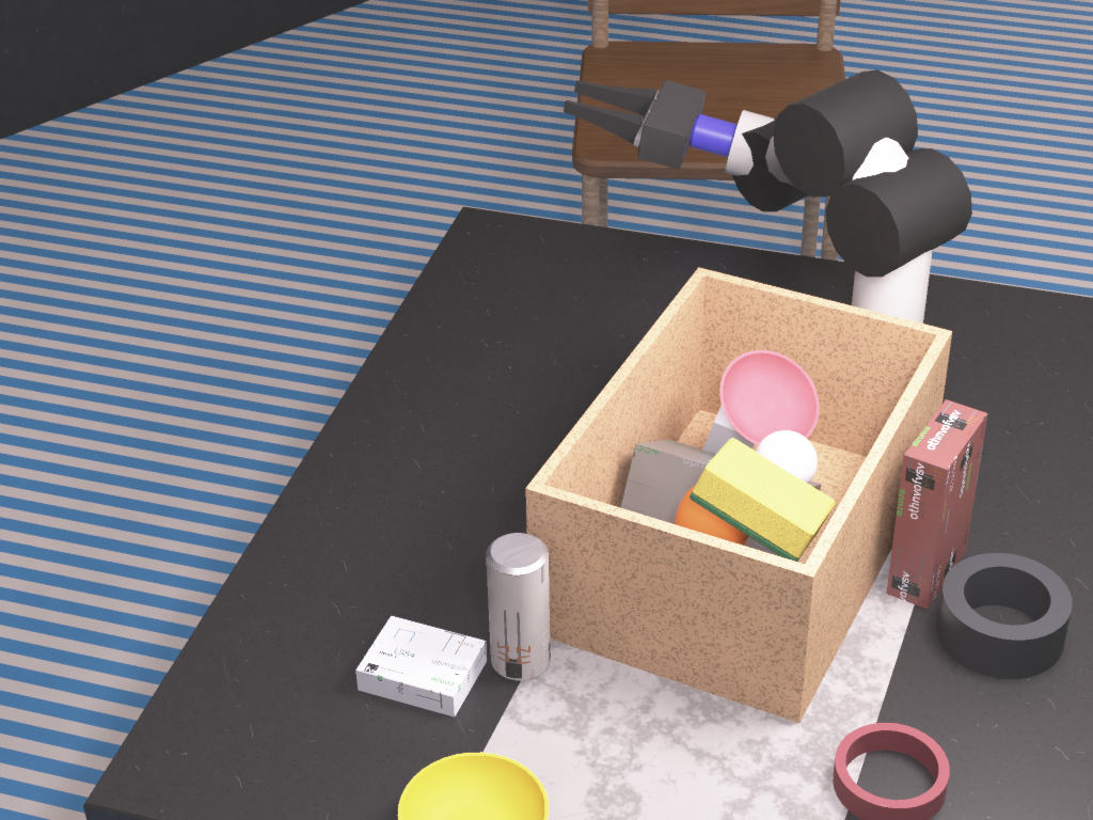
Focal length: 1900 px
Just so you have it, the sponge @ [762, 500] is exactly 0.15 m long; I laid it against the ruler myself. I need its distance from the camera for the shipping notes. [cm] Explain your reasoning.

True span ≈ 15.0 cm (as stated)
Edge pixels: (707, 465), (816, 533)
Span in the image = √((816 - 707)² + (533 - 465)²) = 128 px
Distance from the camera = focal length · true span / span in the image = 1900 · 15.0 / 128 = 222.7 cm
